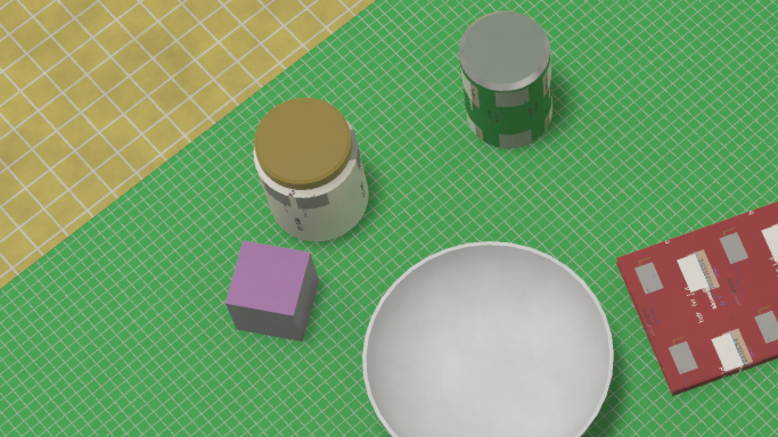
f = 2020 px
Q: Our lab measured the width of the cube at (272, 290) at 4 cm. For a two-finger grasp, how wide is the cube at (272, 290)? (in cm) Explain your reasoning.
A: Physical size ≈ 4.0 cm (from the question)
No estimate is needed, so the answer is 4.0 cm.
